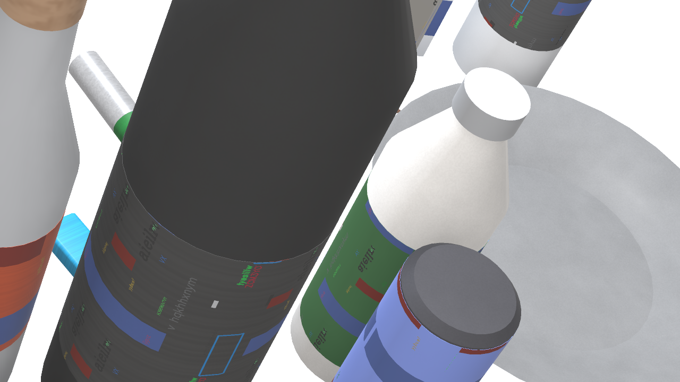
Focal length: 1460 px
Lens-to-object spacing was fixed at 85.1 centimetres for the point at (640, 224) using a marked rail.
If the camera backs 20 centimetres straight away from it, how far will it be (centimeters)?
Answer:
105.1 centimetres
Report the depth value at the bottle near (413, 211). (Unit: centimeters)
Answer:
61.8 centimetres
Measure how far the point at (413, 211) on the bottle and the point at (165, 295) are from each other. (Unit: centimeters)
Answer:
12.3 centimetres
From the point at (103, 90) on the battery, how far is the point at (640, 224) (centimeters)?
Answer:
32.1 centimetres
